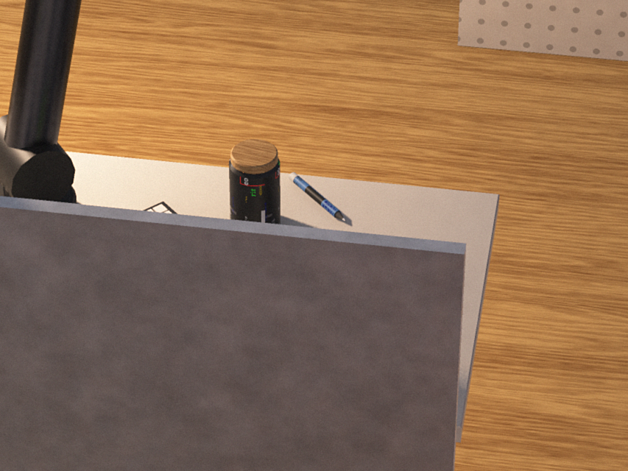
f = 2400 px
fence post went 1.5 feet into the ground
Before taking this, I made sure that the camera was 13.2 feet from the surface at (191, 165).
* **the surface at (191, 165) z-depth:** 13.2 feet
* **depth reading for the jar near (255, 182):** 12.4 feet
